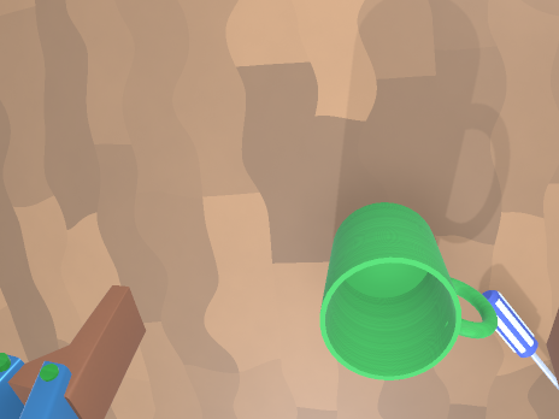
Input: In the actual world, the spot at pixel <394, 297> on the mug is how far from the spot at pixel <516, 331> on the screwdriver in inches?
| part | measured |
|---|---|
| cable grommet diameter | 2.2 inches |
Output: 3.8
